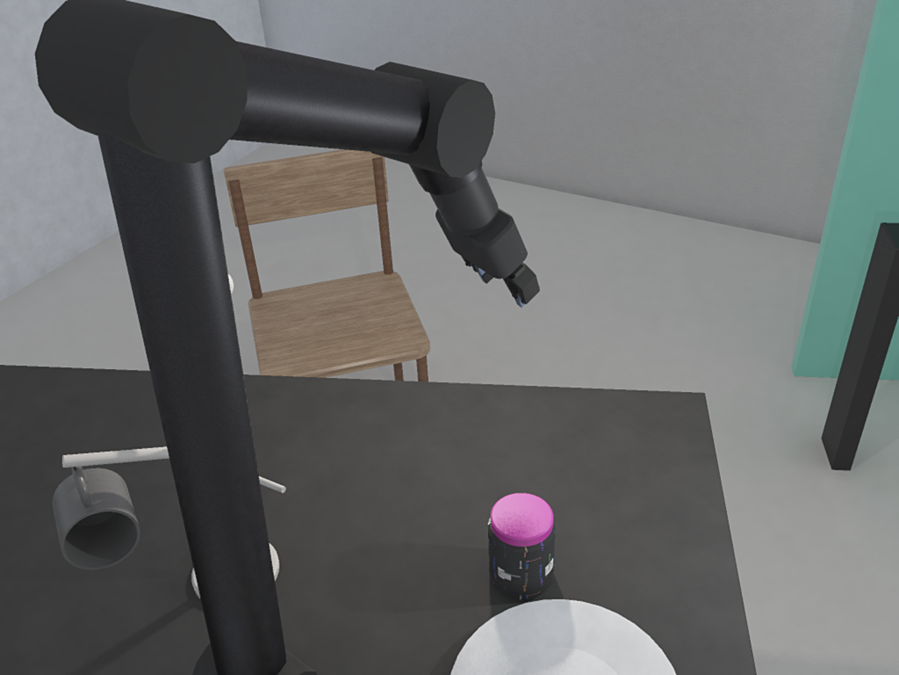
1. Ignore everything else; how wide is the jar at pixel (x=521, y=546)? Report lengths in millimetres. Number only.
80
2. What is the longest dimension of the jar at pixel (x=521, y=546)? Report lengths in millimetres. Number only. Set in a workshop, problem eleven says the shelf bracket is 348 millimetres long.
132
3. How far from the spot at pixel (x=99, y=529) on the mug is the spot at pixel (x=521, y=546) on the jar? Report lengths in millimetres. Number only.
504
